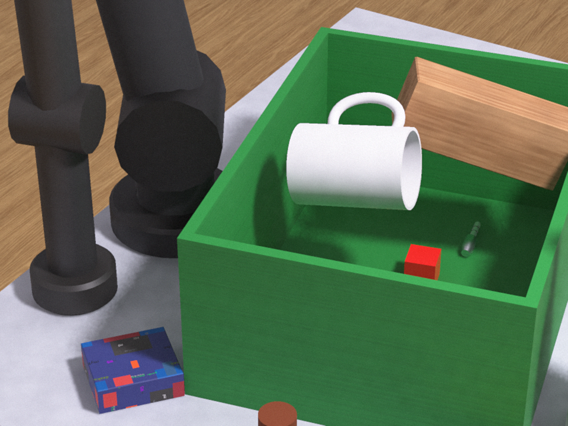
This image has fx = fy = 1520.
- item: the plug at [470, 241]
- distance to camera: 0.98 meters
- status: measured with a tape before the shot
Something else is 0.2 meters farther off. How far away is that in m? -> 1.18 meters
